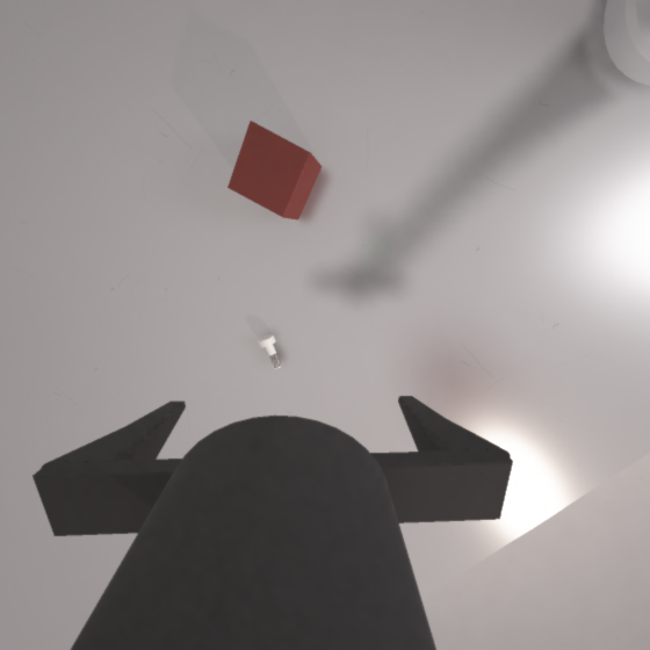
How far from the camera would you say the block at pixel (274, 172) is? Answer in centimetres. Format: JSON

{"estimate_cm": 20}

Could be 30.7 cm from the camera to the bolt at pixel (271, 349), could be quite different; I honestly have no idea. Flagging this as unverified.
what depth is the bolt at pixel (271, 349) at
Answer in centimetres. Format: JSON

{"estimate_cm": 27.9}

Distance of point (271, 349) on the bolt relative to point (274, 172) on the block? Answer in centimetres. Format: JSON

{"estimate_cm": 15}

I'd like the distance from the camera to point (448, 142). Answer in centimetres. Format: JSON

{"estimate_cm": 21.7}

